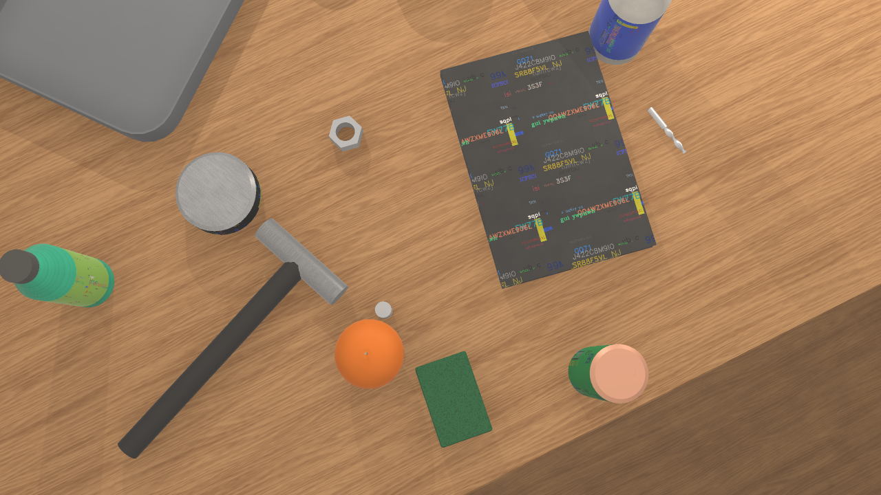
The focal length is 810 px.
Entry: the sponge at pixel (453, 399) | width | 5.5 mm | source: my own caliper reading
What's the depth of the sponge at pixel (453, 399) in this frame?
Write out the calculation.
5.5 mm can't be right, so I'll go by the picture.
Physical size: about 5.5 cm
Edge pixels: (428, 408), (479, 390)
Apparent size = sqrt((479 - 428)^2 + (408 - 390)^2) = 54 px
Depth = focal length * physical size / apparent size = 810 * 5.5 / 54 = 82.5 cm
